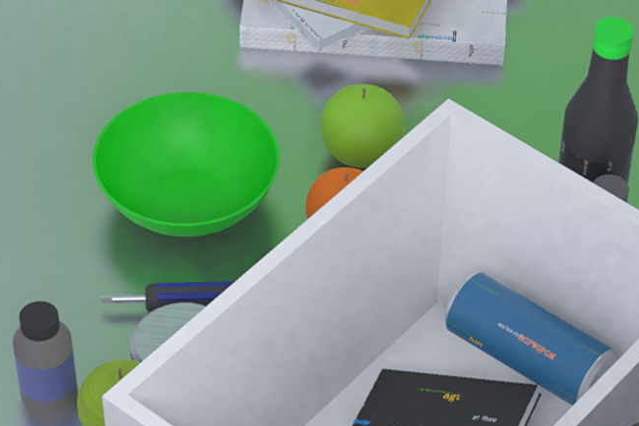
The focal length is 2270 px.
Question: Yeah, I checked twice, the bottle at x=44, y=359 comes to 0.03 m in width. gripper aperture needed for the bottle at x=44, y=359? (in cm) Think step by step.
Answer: Actual size = 3.0 cm (from the question)
There's nothing to calculate: the width is 3.0 cm.
